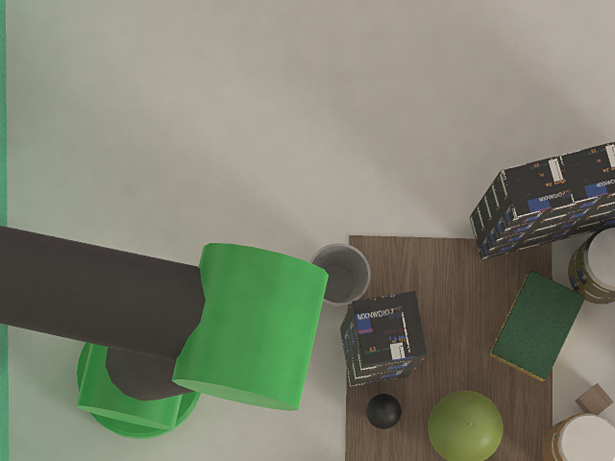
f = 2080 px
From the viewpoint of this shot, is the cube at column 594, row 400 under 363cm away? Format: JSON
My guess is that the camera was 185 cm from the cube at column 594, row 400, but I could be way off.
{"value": true}
